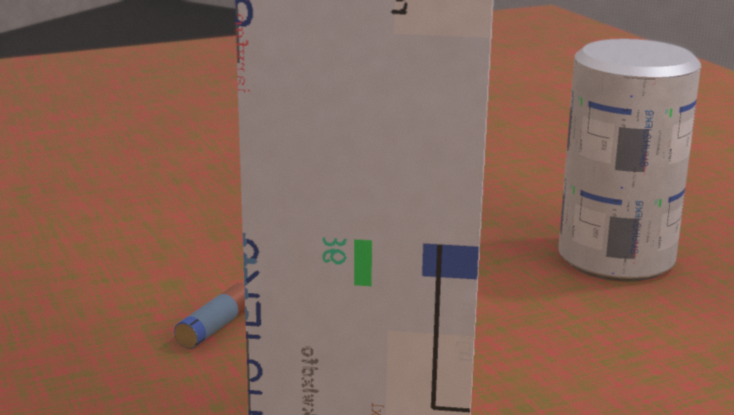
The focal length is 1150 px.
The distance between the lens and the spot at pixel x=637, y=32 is 358.7 cm.
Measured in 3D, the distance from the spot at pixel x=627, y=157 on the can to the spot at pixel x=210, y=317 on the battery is 23.1 cm.
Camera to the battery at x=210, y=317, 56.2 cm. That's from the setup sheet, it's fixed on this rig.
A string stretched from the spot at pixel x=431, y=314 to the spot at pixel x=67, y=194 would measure 41.6 cm.
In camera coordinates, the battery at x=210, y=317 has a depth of 56.2 cm.
